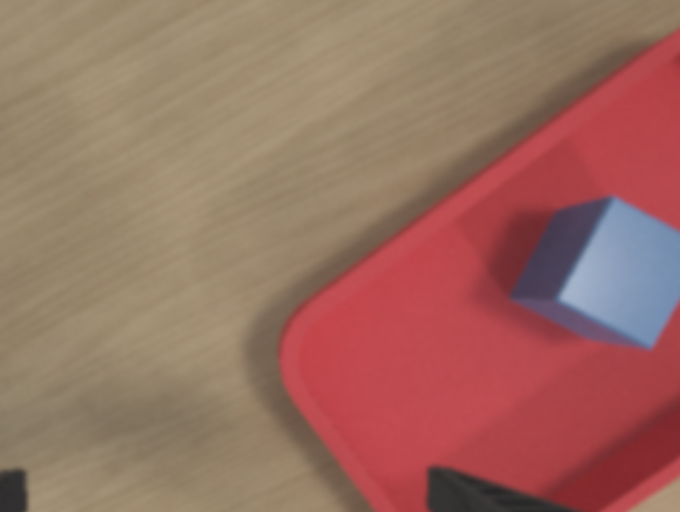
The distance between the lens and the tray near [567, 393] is 26 centimetres.
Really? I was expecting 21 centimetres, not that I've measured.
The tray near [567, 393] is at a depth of 26 centimetres.
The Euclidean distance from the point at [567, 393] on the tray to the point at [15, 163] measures 25 centimetres.
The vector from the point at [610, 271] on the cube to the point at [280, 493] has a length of 15 centimetres.
